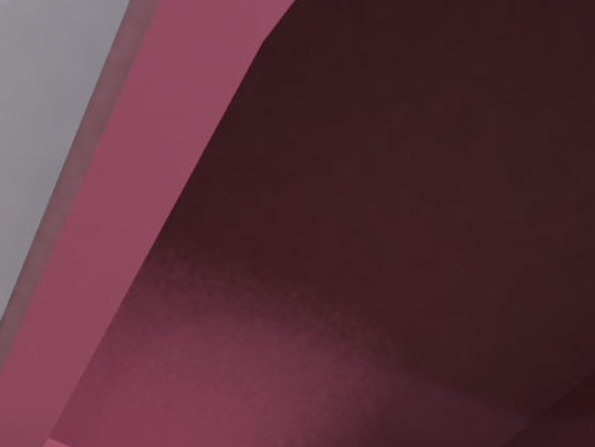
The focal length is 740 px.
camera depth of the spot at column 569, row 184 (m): 0.137
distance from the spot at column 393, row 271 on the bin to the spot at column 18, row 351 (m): 0.089
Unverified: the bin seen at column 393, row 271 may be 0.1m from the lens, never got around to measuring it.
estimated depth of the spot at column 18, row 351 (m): 0.071
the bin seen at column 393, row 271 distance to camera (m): 0.147
